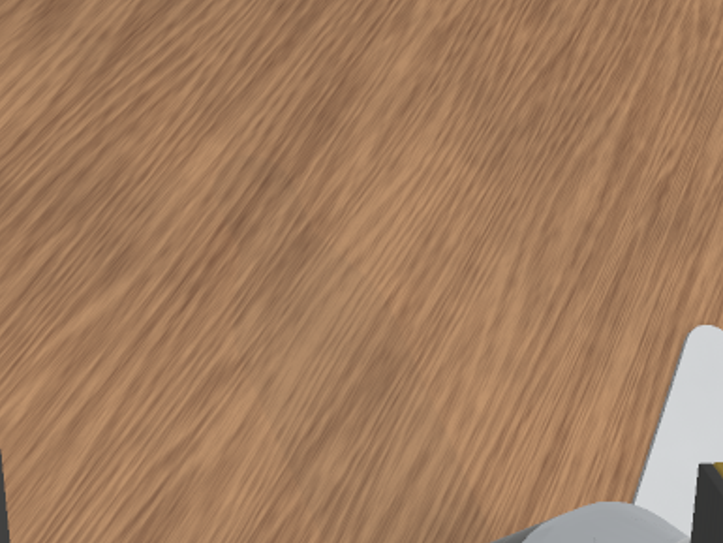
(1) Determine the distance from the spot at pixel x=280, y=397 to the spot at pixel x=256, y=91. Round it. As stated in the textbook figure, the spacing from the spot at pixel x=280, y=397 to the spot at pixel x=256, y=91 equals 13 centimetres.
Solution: 13 centimetres.
